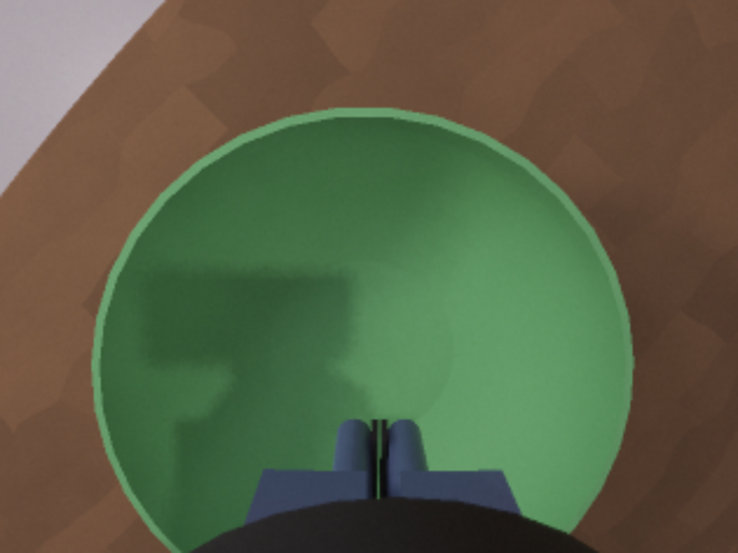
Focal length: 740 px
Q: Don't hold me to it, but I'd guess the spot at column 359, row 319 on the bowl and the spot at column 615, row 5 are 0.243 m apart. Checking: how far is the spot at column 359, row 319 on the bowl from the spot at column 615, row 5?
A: The segment joining the spot at column 359, row 319 on the bowl and the spot at column 615, row 5 has a length of 0.177 m.
